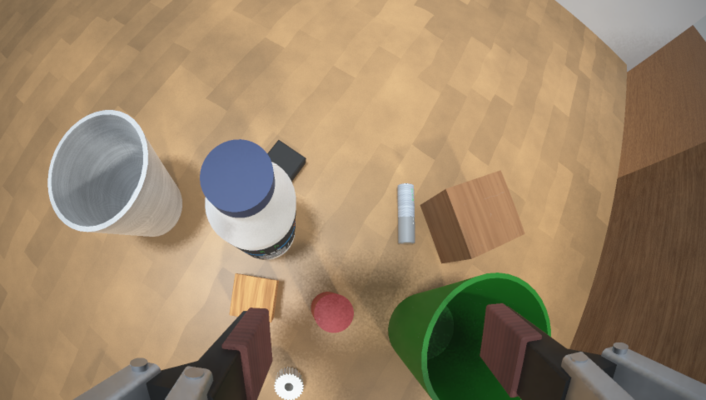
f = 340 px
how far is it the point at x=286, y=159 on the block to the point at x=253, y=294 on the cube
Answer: 110 mm
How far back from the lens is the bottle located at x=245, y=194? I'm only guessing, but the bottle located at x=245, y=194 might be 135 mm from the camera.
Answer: 129 mm
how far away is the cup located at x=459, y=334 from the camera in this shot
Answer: 266 mm
